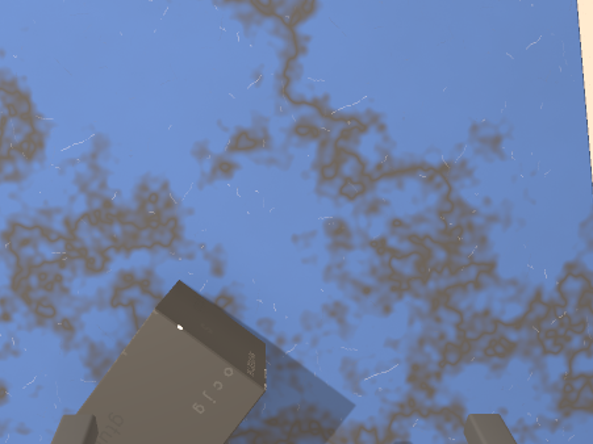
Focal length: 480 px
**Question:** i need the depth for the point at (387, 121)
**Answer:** 299mm

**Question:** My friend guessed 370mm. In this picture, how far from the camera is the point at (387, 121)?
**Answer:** 299mm

